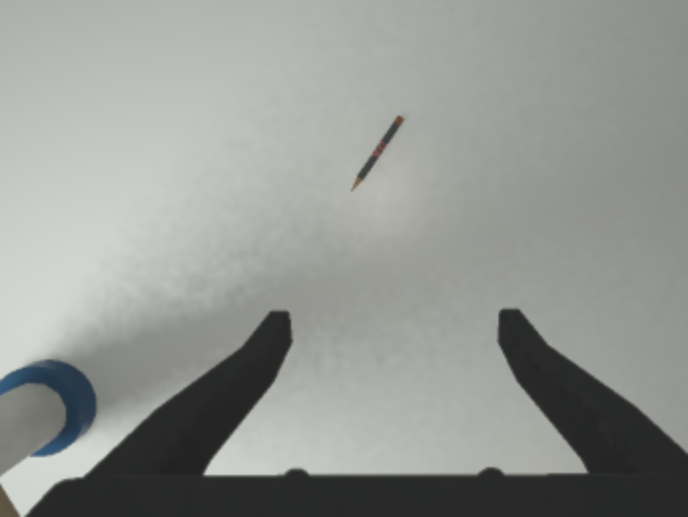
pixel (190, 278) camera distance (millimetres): 409
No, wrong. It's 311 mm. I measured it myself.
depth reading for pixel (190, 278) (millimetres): 311
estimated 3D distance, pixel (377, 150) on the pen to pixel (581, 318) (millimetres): 201
